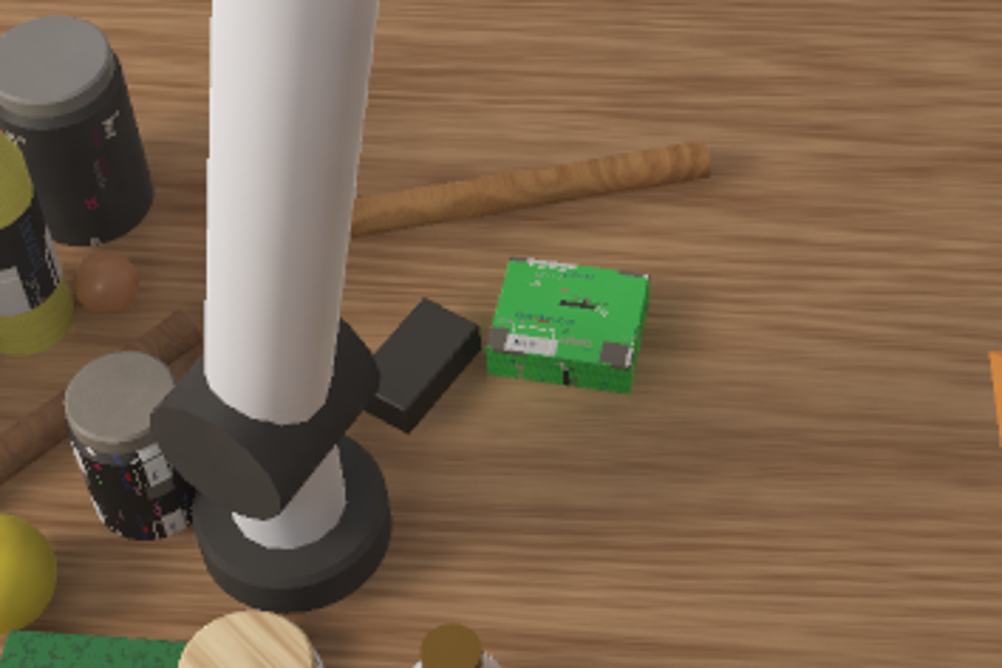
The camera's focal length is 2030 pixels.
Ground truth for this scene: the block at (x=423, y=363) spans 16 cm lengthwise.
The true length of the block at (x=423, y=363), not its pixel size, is 16 cm.
